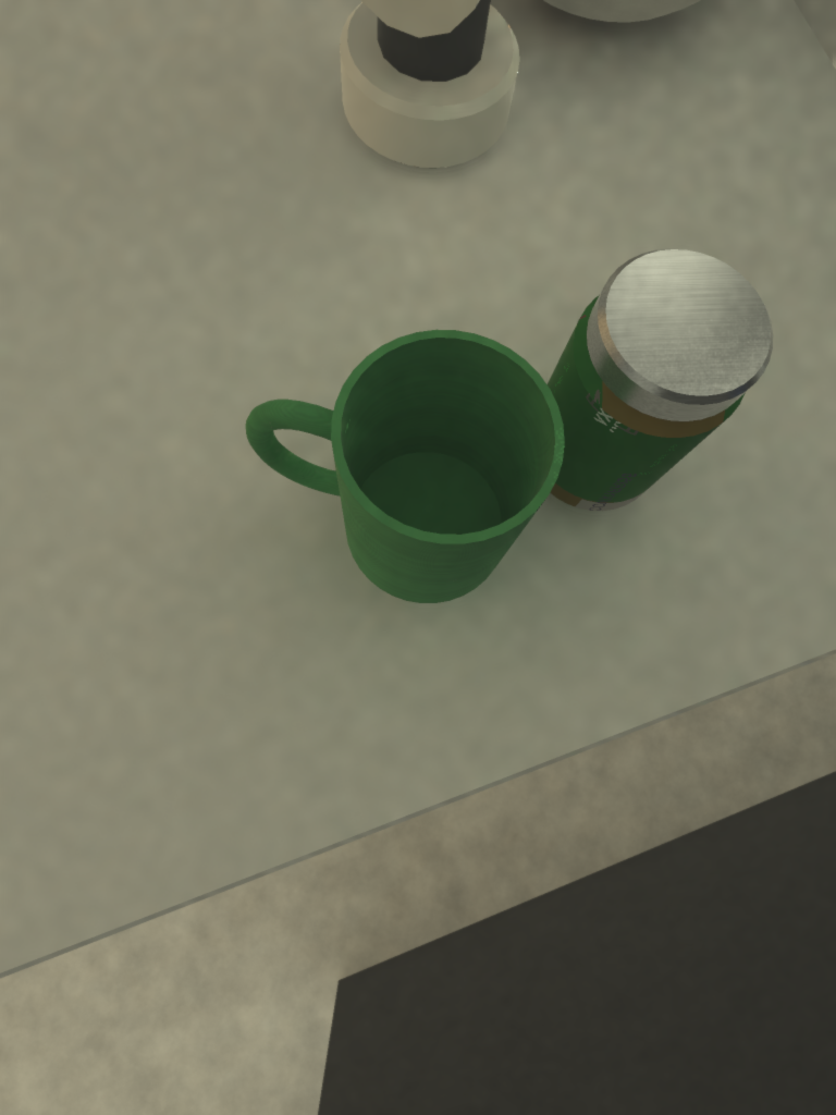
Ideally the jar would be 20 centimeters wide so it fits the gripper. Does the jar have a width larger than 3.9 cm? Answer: yes
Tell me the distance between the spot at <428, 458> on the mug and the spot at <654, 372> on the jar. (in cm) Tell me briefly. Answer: 11.6 cm
